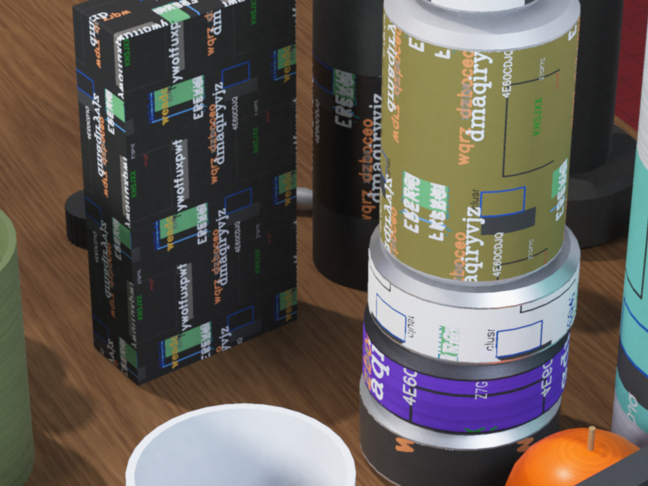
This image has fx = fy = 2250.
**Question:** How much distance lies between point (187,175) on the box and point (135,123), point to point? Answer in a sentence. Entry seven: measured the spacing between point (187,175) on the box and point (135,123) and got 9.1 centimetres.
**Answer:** The 3D distance between point (187,175) on the box and point (135,123) comes to 9.1 centimetres.

